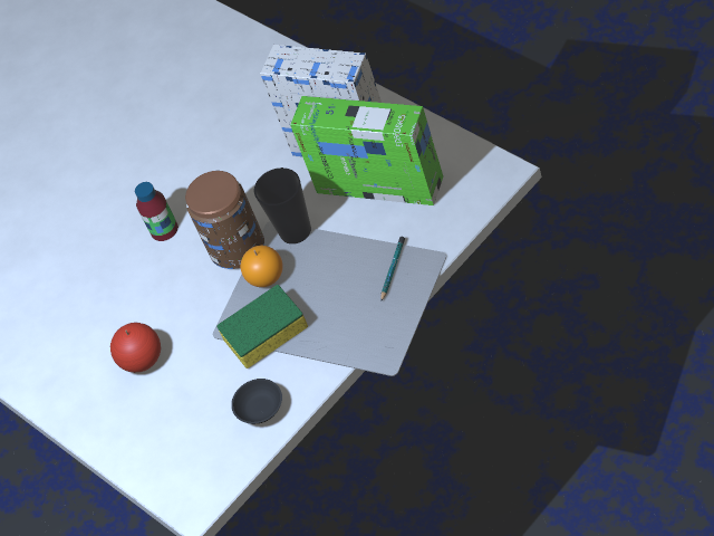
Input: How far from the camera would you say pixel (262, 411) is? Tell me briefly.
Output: The distance from the camera to pixel (262, 411) is 2.62 m.
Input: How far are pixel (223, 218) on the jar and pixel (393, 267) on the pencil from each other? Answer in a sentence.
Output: Measured point to point, pixel (223, 218) on the jar and pixel (393, 267) on the pencil are 0.26 m apart.
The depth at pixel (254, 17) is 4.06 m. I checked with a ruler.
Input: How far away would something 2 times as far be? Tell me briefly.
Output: That comes to 8.12 m.
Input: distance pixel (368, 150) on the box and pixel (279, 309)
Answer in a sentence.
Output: As the crow flies, pixel (368, 150) on the box to pixel (279, 309) is 0.27 m.
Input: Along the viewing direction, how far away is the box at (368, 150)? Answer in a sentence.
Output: The box at (368, 150) has a depth from the camera of 2.71 m.
